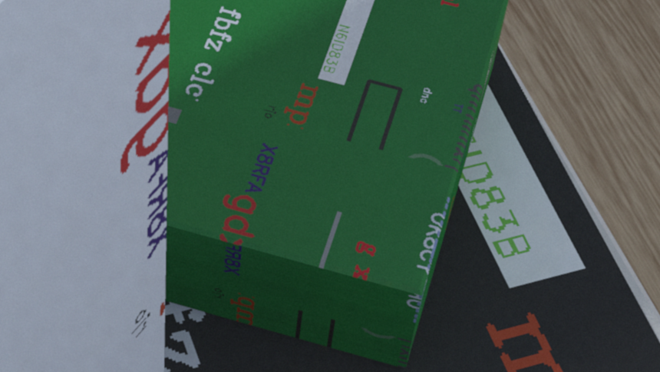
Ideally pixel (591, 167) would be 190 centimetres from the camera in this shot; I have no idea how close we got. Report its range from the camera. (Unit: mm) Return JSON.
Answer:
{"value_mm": 1470}
